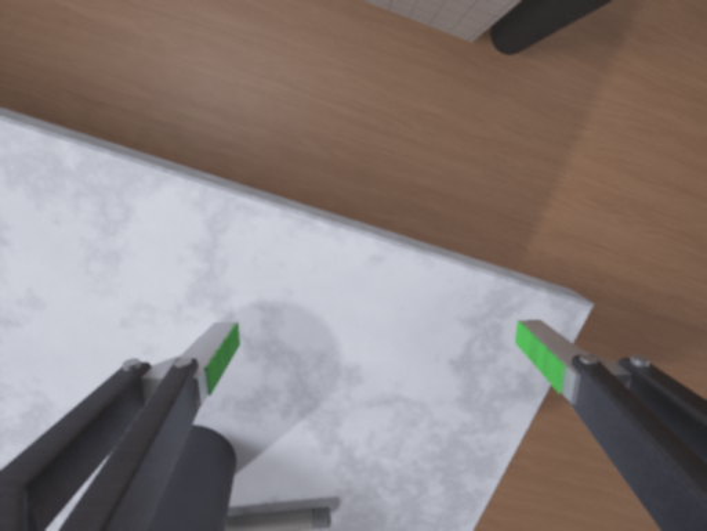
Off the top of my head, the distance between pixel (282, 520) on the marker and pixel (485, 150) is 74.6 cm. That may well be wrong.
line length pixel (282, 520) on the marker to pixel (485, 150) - 82.8 cm
